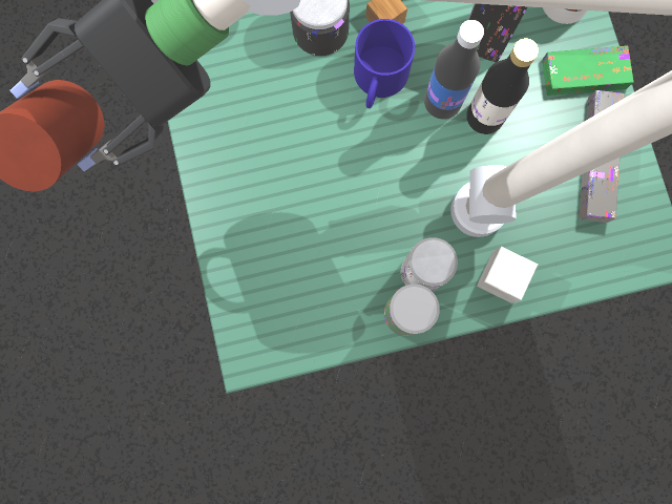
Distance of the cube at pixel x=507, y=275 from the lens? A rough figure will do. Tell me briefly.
Estimated at 38 inches.
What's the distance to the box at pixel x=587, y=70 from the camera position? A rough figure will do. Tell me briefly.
41 inches or so.
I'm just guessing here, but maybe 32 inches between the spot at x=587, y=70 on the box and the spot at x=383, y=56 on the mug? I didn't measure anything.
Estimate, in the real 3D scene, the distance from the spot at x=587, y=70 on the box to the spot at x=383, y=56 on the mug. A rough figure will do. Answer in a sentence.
I get 12 inches.
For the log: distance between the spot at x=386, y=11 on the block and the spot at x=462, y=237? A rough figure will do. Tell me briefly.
Close to 14 inches.
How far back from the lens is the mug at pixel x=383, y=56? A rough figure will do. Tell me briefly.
Somewhere near 42 inches.
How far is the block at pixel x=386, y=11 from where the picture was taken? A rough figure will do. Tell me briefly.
Maybe 41 inches.
